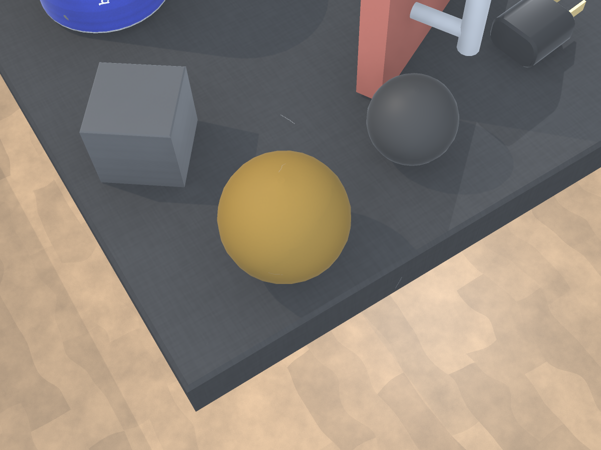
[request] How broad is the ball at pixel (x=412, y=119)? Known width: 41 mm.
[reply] 41 mm
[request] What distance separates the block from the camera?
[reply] 351 mm
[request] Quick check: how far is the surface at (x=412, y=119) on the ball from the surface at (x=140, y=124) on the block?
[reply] 119 mm
